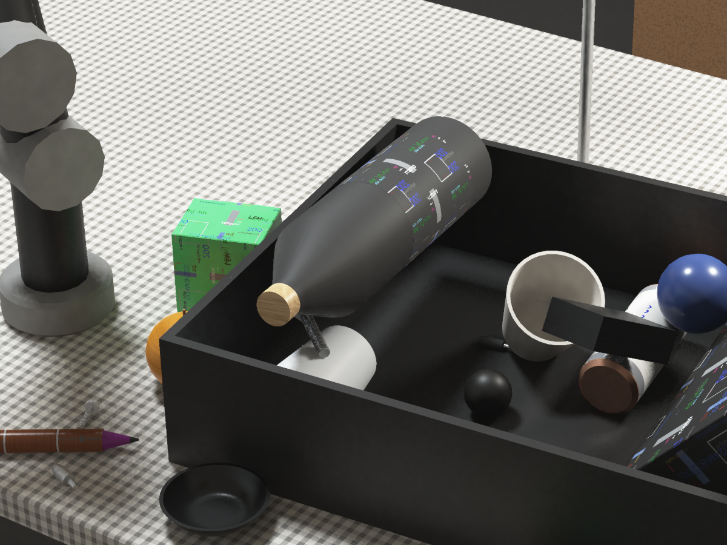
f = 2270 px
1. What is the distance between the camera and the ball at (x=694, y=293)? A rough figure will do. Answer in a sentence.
The distance from the camera to the ball at (x=694, y=293) is 1.9 m.
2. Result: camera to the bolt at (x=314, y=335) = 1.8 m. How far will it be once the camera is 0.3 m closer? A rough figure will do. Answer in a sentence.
It works out to 1.5 m.
